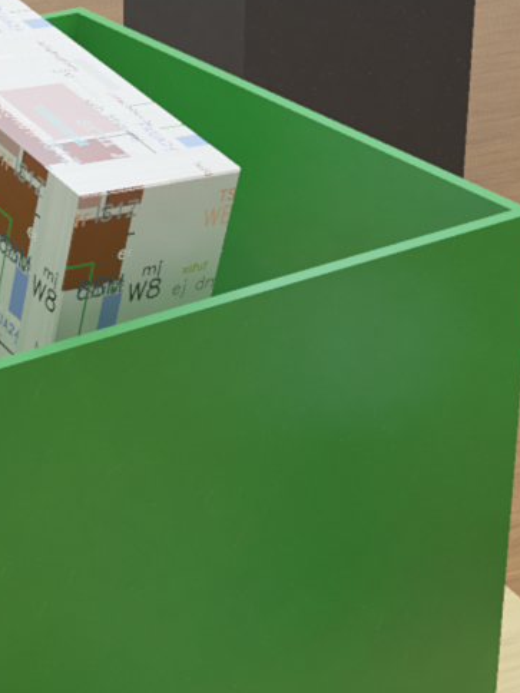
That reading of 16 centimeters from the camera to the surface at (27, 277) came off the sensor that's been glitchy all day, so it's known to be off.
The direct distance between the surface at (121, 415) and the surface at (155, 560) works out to 6.1 centimeters.
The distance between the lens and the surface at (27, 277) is 74.4 centimeters.
